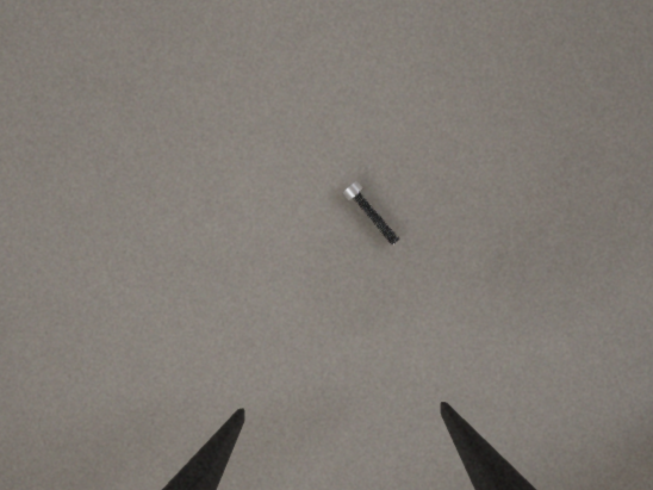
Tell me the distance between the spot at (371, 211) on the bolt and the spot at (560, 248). 10.3 cm.
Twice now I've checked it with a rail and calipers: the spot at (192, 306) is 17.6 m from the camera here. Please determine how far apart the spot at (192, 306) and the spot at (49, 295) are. 7.1 cm.
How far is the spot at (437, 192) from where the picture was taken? 16.8 cm.
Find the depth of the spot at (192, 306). That 17.6 m doesn't fit this picture. I'd estimate 17.6 cm.
